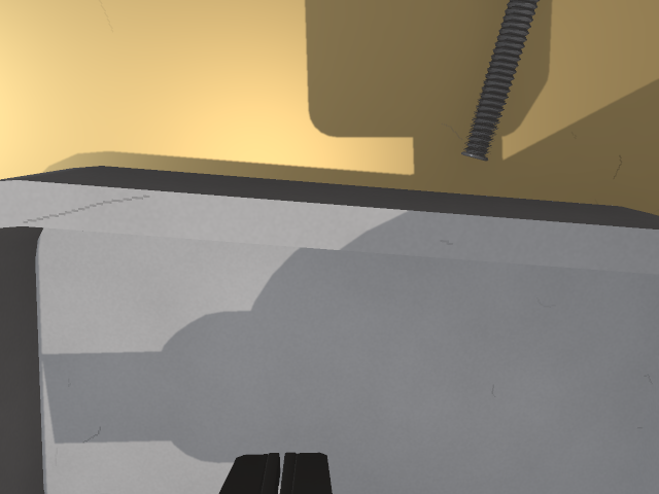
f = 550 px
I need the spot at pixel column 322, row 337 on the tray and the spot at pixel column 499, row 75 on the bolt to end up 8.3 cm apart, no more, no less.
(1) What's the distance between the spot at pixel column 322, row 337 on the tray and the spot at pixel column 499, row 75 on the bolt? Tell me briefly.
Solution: That's roughly 6.8 cm.
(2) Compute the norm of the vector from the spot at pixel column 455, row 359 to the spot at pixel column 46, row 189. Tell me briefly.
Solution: Straight line: 9.2 cm.
